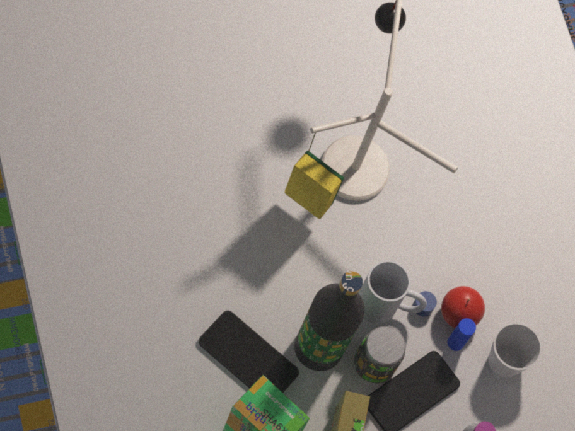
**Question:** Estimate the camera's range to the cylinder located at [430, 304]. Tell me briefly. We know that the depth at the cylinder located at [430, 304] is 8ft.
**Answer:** Depth: 8ft.

